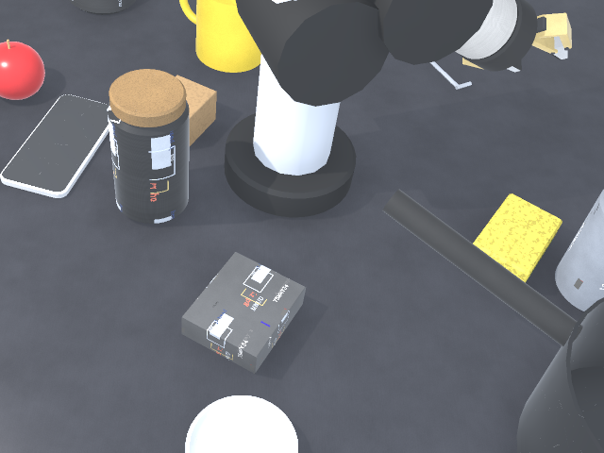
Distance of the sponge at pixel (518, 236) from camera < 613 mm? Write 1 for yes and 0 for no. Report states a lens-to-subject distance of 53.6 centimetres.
1
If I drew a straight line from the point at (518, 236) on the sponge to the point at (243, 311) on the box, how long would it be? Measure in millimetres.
Approx. 209 mm
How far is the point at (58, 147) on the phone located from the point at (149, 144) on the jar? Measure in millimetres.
Approx. 127 mm
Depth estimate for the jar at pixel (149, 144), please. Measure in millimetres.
Approx. 473 mm
